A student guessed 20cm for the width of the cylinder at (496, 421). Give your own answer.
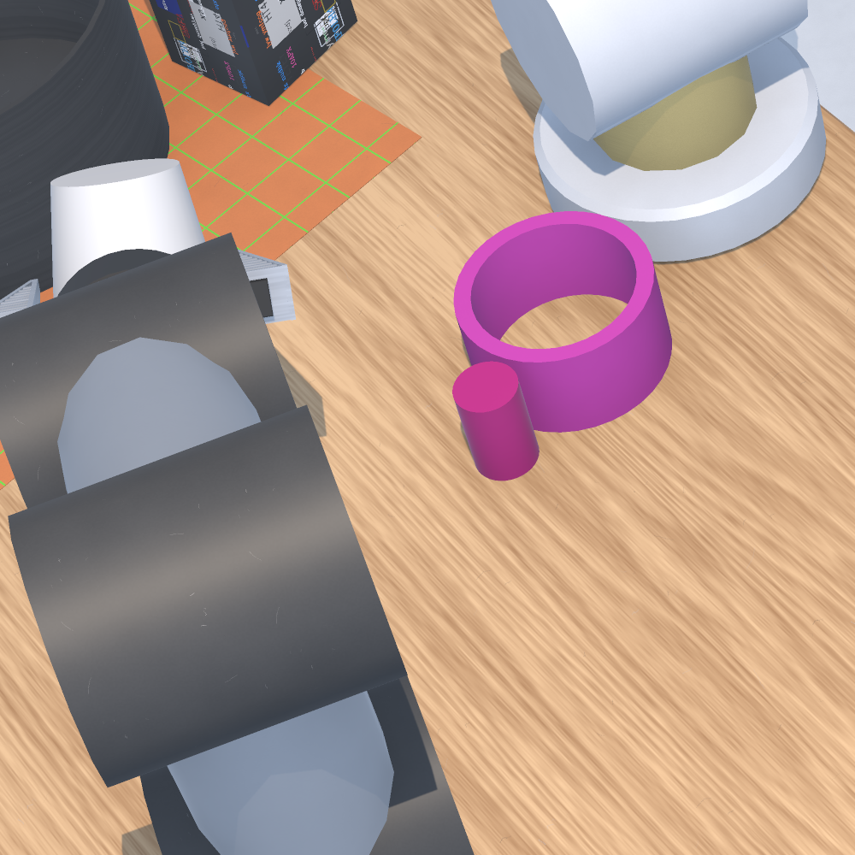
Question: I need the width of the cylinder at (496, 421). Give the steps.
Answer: Distance ≈ 163.7 cm
Edges: (464, 431), (527, 411)
Size in the image = √((527 - 464)² + (431 - 411)²) = 66 px
Focal length ≈ 3700 px
Physical size = distance · size in the image / focal length = 163.7 · 66 / 3700 = 2.9 cm
